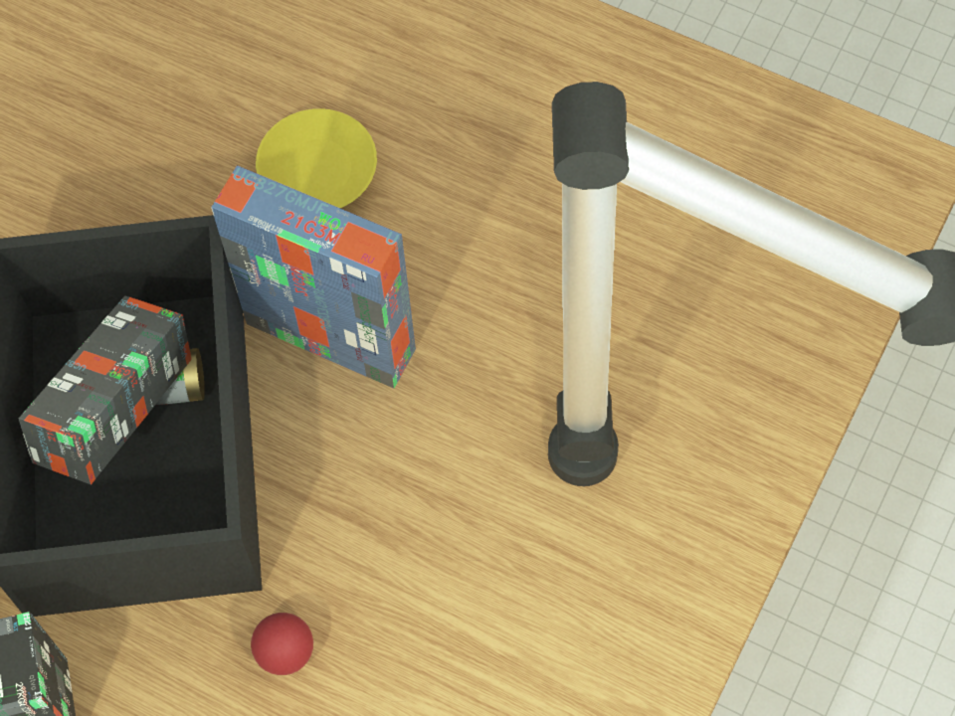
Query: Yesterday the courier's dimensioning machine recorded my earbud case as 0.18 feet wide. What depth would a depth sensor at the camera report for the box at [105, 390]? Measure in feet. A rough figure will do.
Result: About 7 feet
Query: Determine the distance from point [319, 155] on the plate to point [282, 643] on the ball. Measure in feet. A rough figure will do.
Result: About 2 feet
